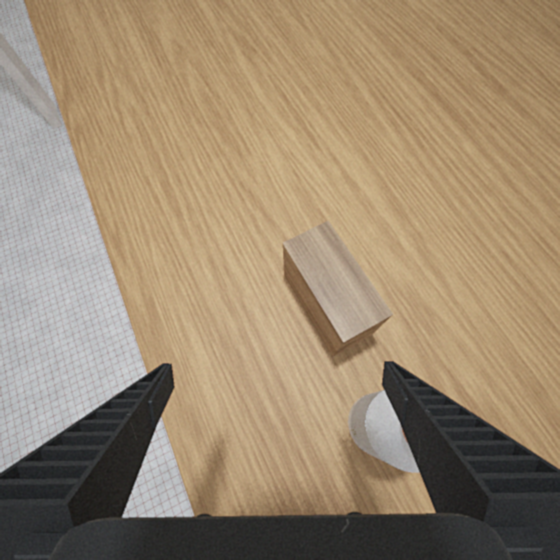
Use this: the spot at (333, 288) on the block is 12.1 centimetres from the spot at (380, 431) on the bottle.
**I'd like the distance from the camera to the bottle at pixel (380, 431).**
23.3 centimetres from the camera.

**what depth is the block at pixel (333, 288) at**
Depth: 30.2 centimetres.

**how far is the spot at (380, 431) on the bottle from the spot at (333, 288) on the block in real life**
I get 12.1 centimetres.

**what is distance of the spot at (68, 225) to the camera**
It's 120.4 centimetres away.

